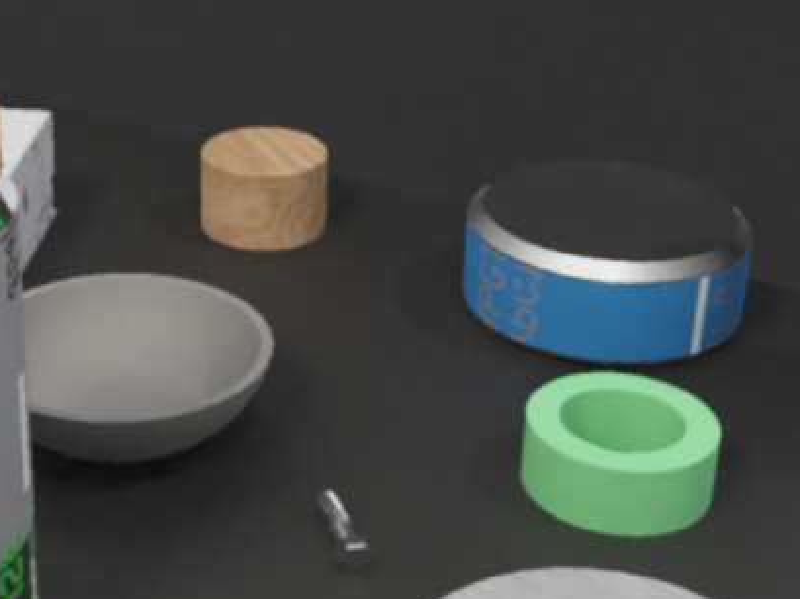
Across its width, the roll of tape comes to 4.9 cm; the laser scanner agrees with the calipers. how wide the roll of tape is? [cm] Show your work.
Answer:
Physical span ≈ 4.9 cm (given)
There's nothing to calculate: the width is 4.9 cm.
